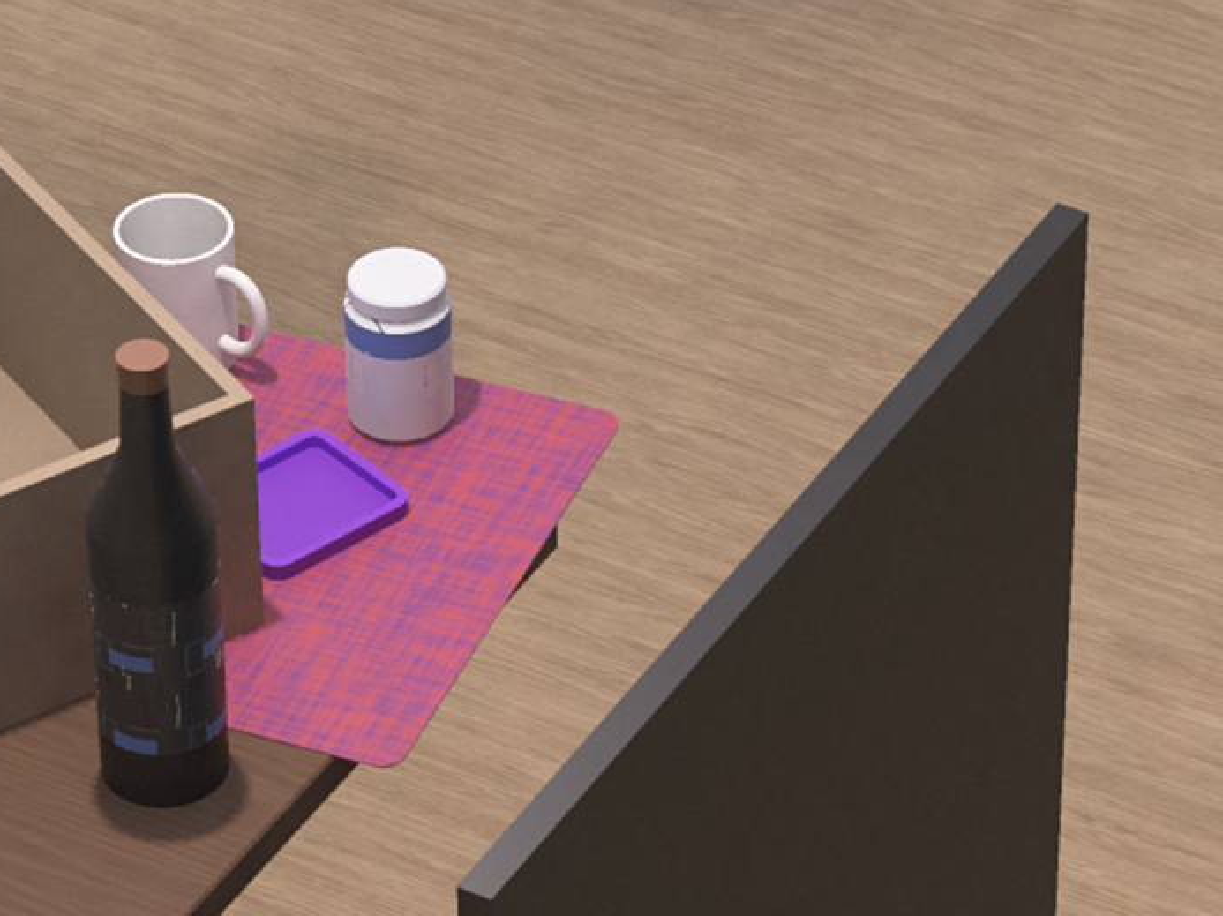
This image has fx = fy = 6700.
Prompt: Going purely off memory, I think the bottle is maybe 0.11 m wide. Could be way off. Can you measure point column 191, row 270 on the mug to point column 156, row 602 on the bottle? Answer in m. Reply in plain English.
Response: I'd say 0.41 m.

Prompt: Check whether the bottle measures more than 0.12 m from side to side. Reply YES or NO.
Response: NO

